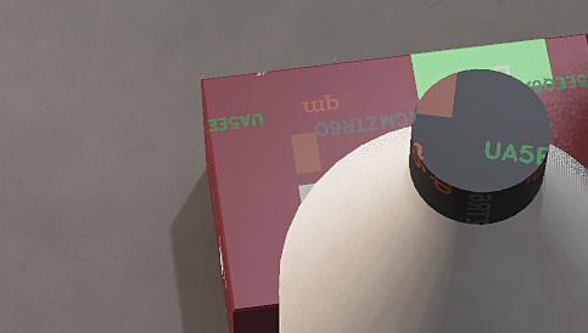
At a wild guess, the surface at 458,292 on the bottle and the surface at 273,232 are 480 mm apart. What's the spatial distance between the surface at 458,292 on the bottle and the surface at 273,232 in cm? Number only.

24.5

